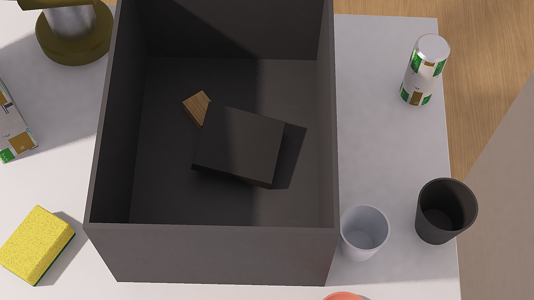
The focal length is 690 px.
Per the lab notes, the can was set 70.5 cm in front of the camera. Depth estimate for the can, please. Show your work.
Depth = 70.5 cm (given)
No estimate is needed, so the answer is 70.5 cm.
